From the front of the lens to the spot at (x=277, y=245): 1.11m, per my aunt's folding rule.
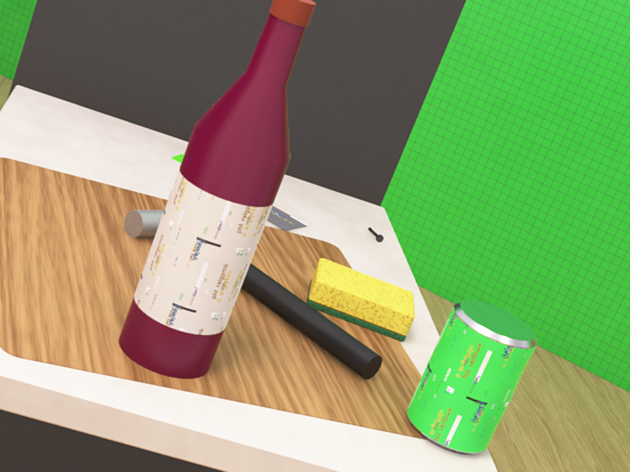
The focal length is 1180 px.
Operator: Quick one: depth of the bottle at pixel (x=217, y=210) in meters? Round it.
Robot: The depth is 0.75m.
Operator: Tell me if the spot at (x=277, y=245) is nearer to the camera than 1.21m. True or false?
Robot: True
